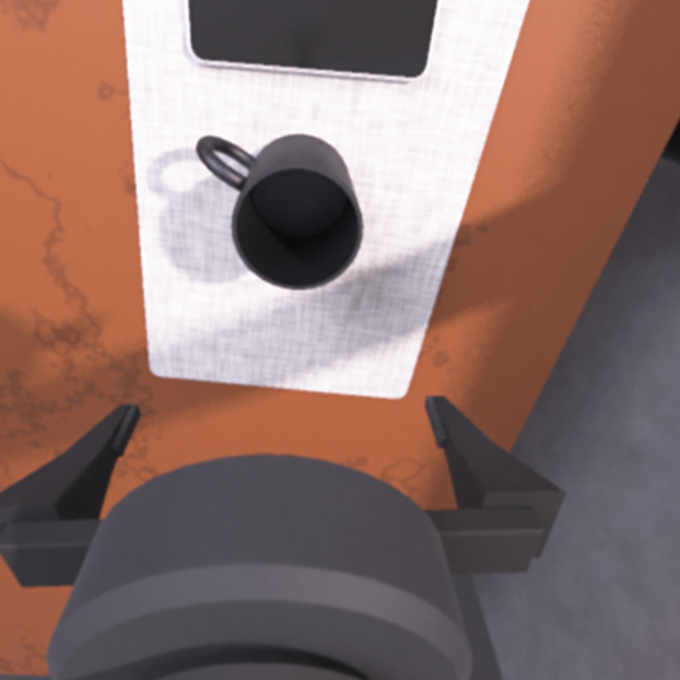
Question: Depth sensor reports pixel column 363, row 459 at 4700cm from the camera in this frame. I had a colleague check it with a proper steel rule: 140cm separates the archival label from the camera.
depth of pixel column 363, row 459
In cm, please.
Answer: About 53.3cm, going by the photo. Is 4700cm a typo?

